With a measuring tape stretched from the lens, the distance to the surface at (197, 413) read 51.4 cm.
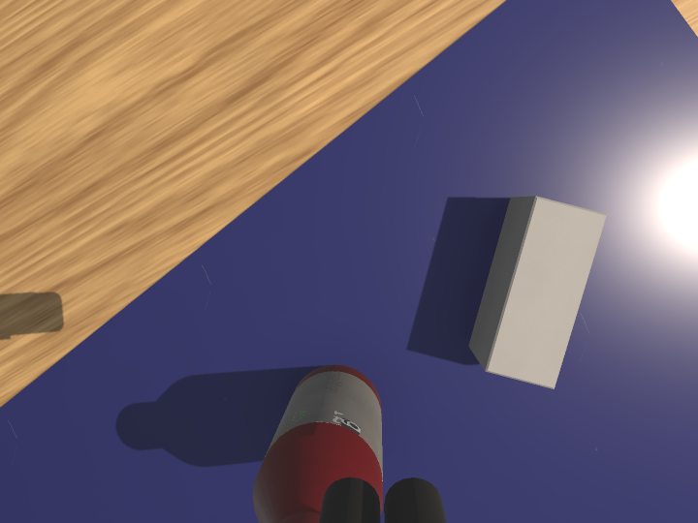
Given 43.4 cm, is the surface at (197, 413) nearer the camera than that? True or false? False.
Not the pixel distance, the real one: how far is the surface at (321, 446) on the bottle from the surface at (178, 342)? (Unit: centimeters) From the surface at (321, 446) on the bottle to the surface at (178, 342) it is 21.6 cm.
